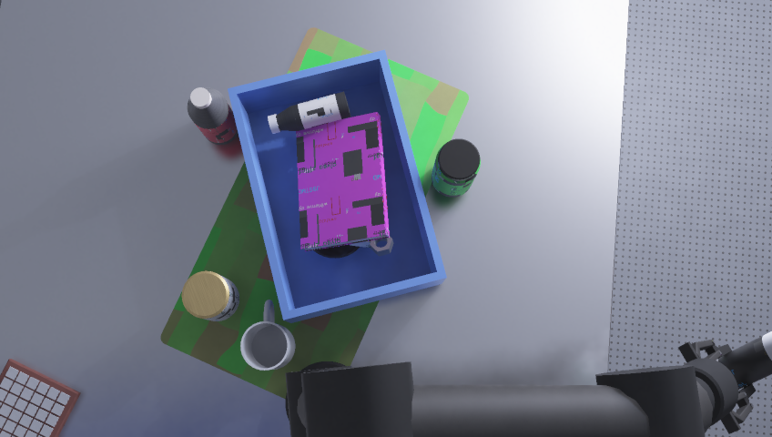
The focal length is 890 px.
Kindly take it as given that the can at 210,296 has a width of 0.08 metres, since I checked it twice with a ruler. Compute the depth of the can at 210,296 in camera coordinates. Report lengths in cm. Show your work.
Real size = 8.0 cm, as given
Edge pixels: (200, 317), (220, 276)
Size in pixels = √((220 - 200)² + (317 - 276)²) = 46 px
Distance from the camera = focal length × real size / size in pixels = 890 × 8.0 / 46 = 154.8 cm
